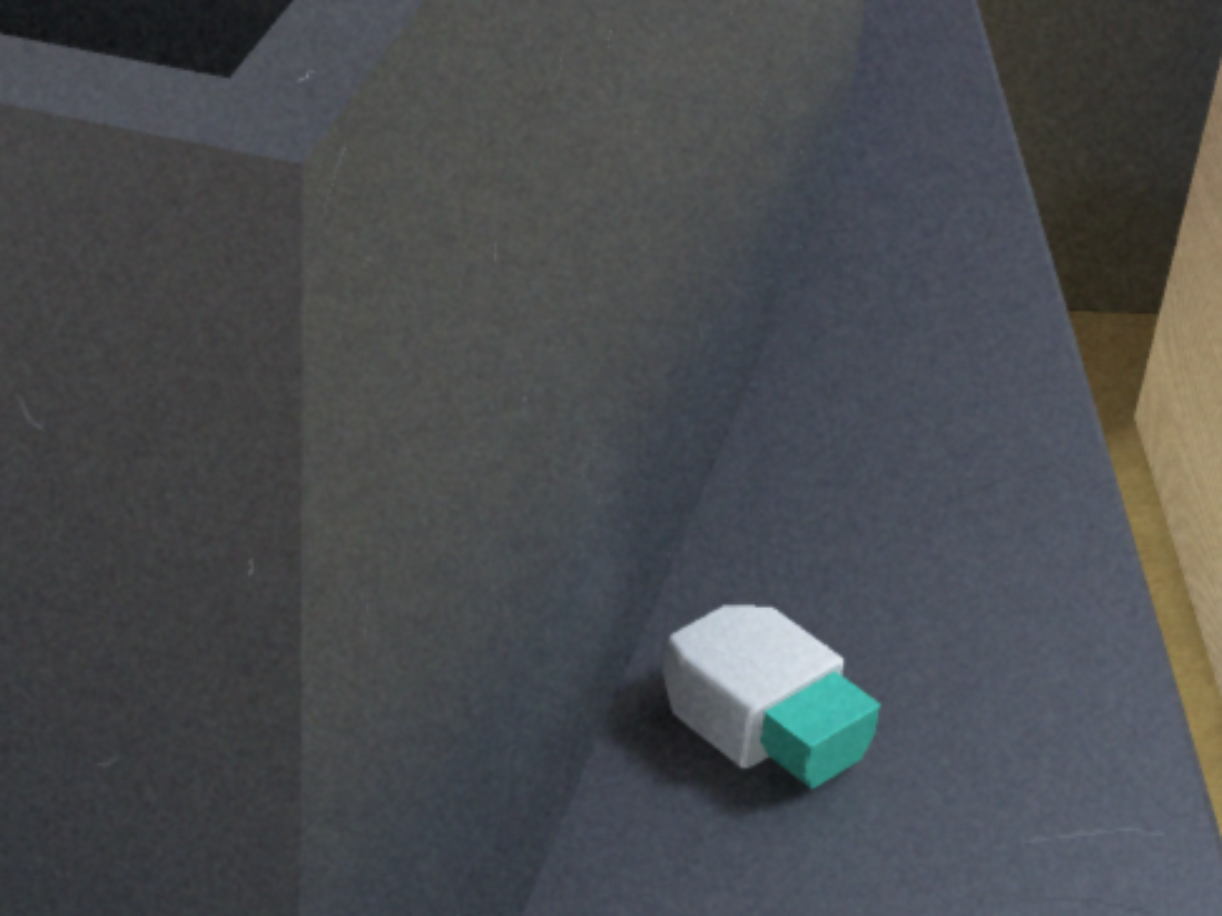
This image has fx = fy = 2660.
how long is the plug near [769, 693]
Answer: ~3.2 cm
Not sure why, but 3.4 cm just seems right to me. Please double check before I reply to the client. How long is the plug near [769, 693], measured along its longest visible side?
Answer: ~3.2 cm
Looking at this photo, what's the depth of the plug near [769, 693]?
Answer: ~38.8 cm
